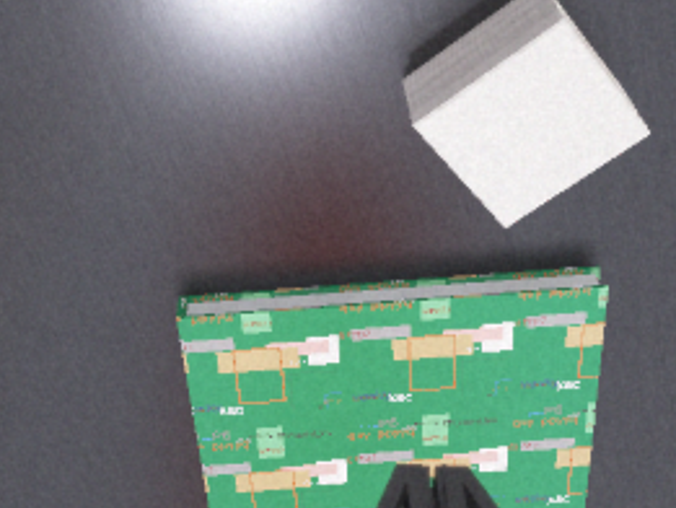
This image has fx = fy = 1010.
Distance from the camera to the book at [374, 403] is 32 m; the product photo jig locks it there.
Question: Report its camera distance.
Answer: It looks closer to 31.7 centimetres, so I'd double-check that 32 m.

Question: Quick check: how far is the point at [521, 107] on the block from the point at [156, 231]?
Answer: About 11 centimetres, straight-line.

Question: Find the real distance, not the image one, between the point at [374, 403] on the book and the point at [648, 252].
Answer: Around 9.4 centimetres, point to point.

